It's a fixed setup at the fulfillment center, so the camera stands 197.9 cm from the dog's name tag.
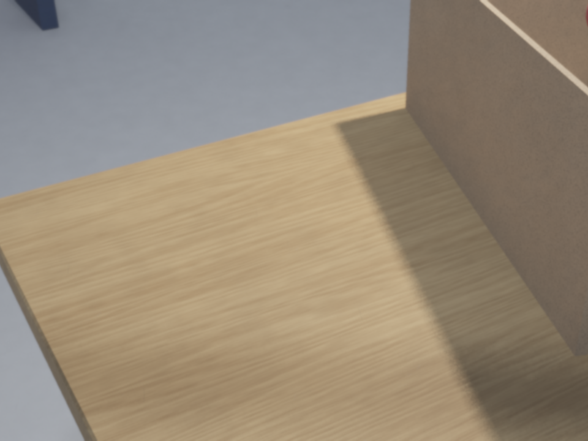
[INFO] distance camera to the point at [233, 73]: 269.2 cm
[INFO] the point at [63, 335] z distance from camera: 60.9 cm
